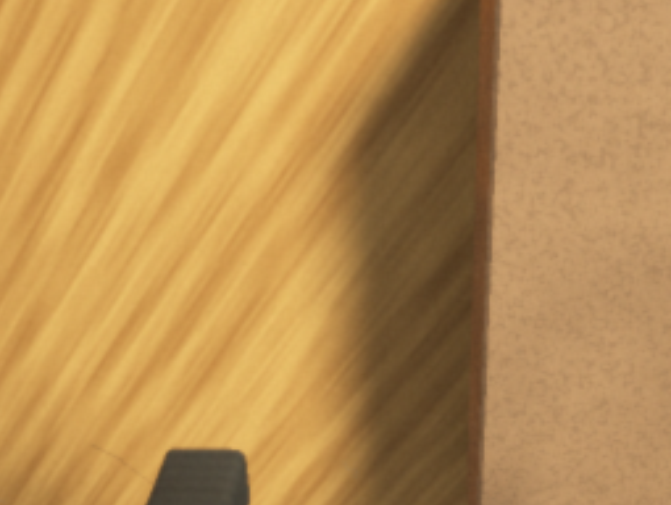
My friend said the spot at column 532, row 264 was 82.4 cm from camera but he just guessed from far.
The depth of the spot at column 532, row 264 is 13.8 cm.
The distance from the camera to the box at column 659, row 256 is 13.5 cm.
